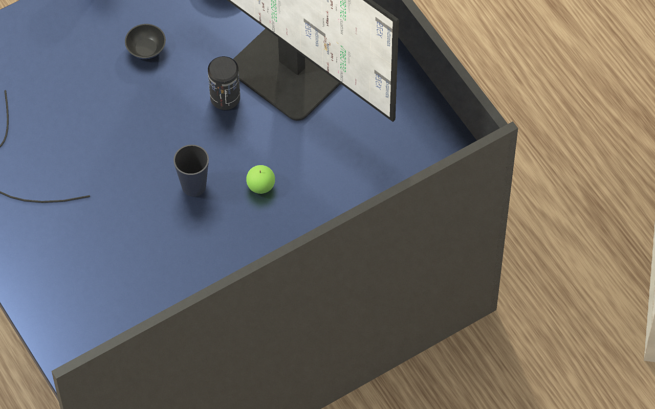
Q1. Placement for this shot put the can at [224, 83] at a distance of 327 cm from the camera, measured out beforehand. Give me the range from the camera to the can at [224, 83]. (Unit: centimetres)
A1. 327 cm.

